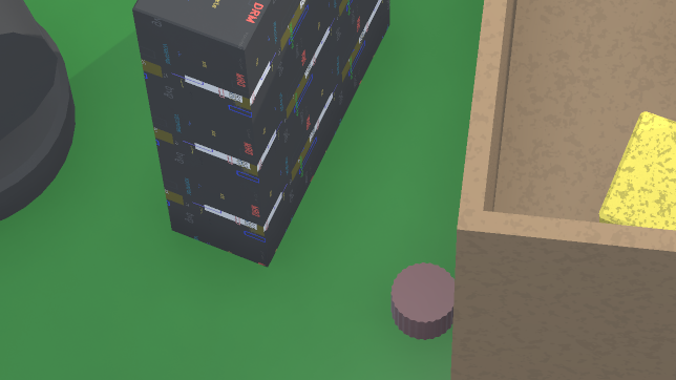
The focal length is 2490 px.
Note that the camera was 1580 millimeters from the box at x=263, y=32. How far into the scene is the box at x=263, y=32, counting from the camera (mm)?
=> 1580 millimeters
